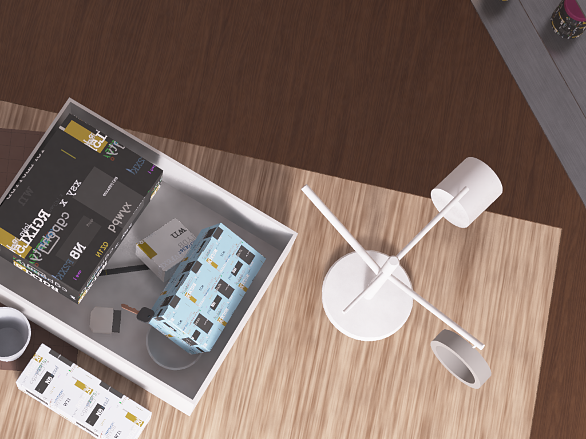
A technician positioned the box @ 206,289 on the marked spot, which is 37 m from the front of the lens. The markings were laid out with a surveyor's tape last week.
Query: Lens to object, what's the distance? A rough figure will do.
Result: I think there's been a mix-up: it looks like 2.2 m, not 37 m.
